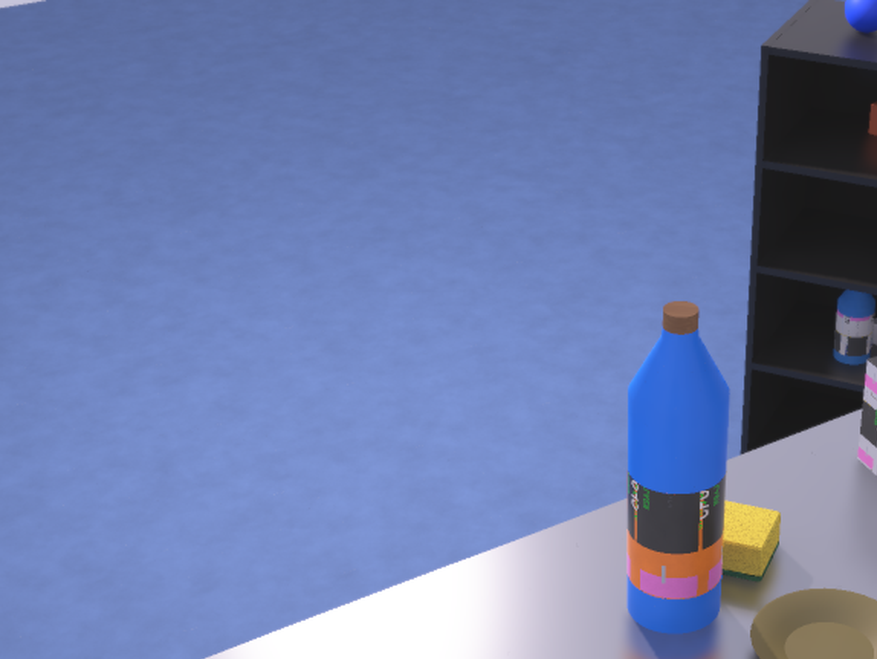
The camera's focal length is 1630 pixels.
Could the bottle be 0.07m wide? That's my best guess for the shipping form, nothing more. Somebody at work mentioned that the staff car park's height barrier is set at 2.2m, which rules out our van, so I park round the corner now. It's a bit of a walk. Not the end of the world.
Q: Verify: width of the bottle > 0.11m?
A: no
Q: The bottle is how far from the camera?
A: 1.4m
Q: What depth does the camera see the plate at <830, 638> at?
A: 1.49m
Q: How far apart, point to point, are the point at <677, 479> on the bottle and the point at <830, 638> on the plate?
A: 0.22m
